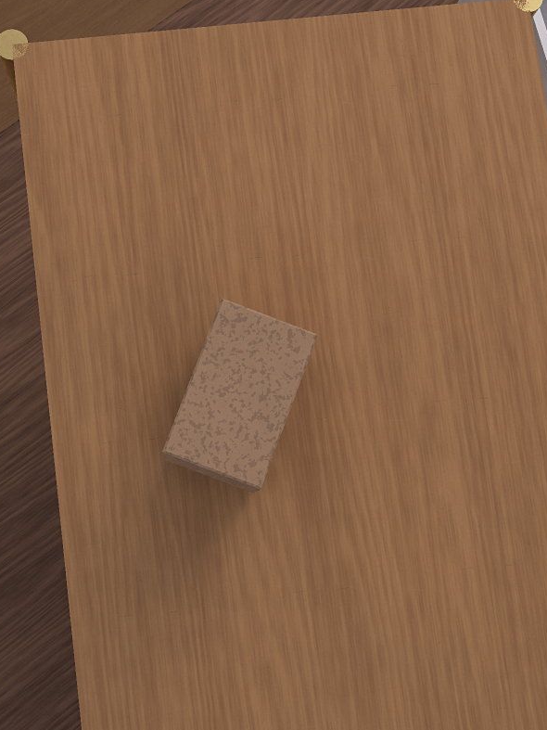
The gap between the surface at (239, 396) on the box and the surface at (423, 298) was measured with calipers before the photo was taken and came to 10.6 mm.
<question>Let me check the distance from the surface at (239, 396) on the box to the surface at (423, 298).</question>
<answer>About 10.6 cm, going by the photo. Is 10.6 mm a typo?</answer>
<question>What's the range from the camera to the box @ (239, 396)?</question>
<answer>41.4 cm.</answer>
